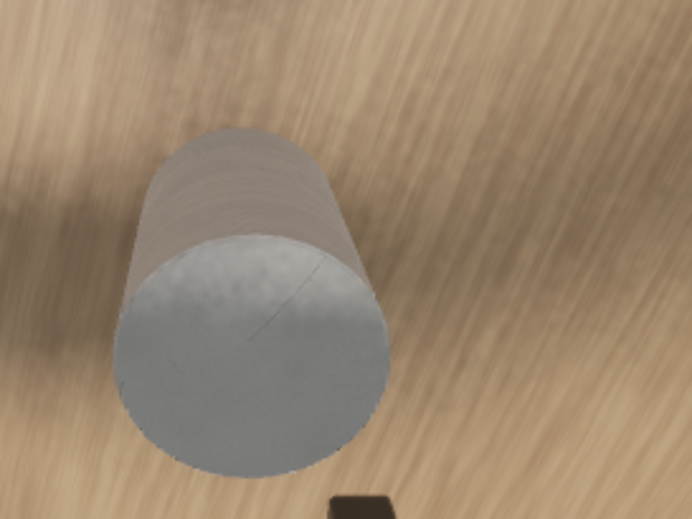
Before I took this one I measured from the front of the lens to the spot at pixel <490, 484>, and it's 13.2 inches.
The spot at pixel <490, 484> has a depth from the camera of 13.2 inches.
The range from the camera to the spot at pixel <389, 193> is 11.2 inches.
